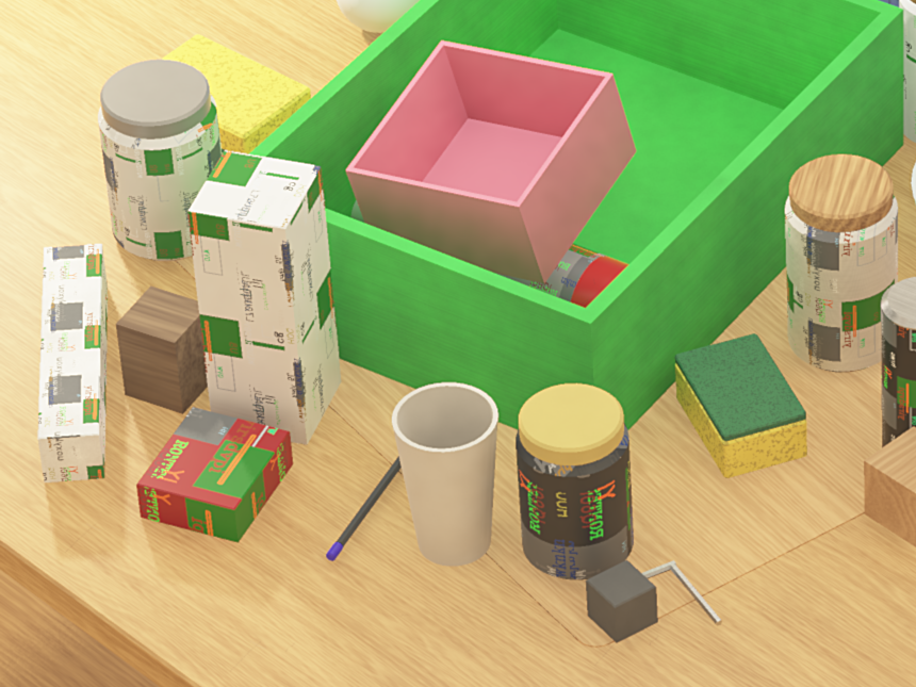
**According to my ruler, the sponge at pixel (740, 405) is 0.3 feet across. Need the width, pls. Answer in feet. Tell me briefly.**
I'll go with the given 0.3 feet.

